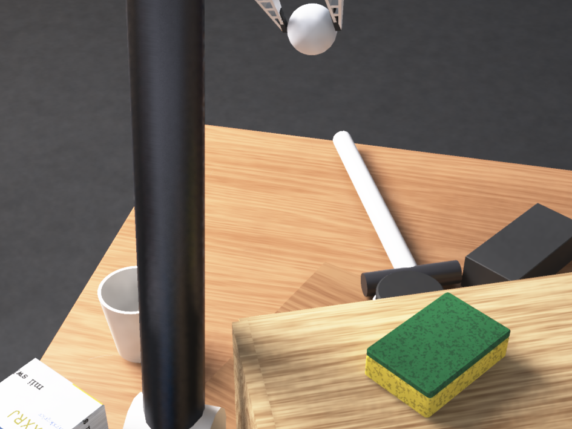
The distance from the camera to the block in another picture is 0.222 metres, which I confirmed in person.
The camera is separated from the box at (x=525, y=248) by 1.049 metres.
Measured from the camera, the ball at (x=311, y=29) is 1.042 metres away.
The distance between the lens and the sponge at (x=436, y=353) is 0.642 metres.
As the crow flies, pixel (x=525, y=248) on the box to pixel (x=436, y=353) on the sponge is 0.447 metres.
